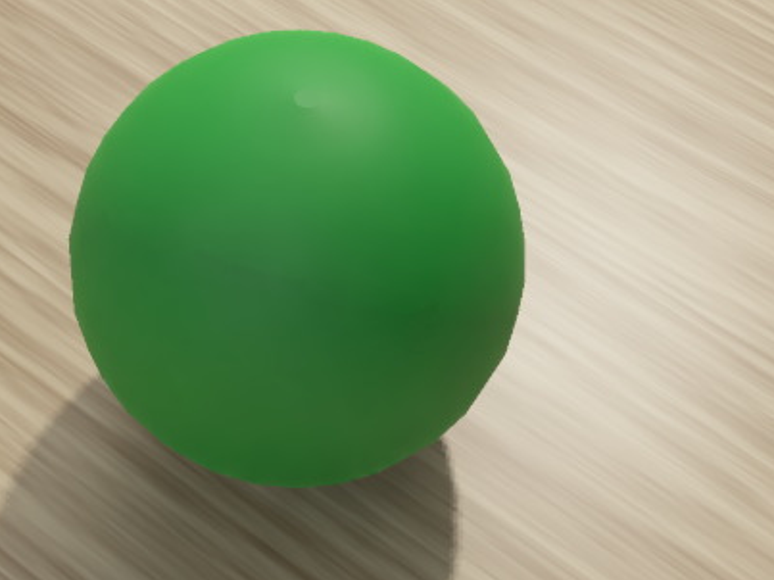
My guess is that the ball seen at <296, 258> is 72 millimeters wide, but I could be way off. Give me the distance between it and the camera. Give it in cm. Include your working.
Actual span ~ 5.4 cm
Edge pixels: (100, 370), (492, 146)
Span in pixels = sqrt((492 - 100)**2 + (370 - 146)**2) = 451 px
Focal length ~ 1890 px
Distance = focal length * actual span / span in pixels = 1890 * 5.4 / 451 = 22.6 cm
